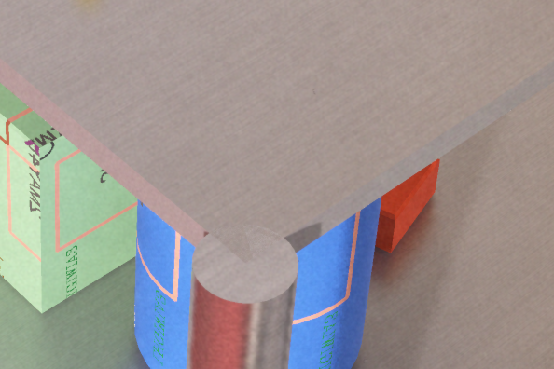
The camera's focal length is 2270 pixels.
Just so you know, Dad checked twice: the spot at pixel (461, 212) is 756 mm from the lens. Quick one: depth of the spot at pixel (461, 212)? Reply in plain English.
756 mm.
